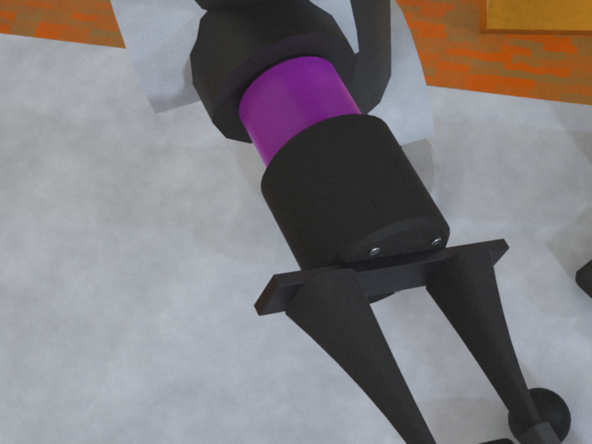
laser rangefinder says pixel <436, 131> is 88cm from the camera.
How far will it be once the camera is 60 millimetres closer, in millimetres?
820 millimetres
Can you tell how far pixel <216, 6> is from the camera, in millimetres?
about 488 millimetres
